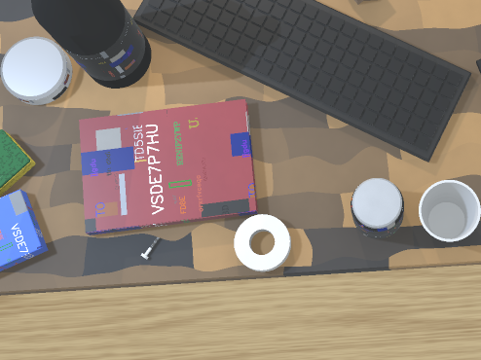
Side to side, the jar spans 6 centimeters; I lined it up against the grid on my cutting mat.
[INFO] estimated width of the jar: 6 centimeters
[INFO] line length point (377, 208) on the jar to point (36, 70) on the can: 46 centimeters
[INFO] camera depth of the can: 142 centimeters
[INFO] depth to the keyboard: 145 centimeters
